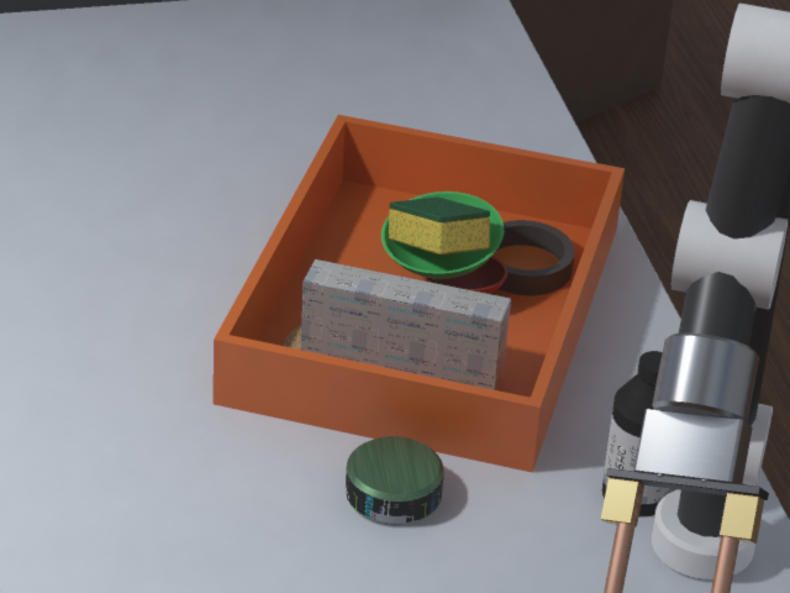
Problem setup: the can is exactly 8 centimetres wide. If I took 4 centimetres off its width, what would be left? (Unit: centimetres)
Going by the figure you gave, it's 4 centimetres.
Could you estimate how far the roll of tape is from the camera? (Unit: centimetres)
The depth at the roll of tape is 231 centimetres.
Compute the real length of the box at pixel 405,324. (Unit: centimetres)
The overall length of the box at pixel 405,324 works out to 18 centimetres.
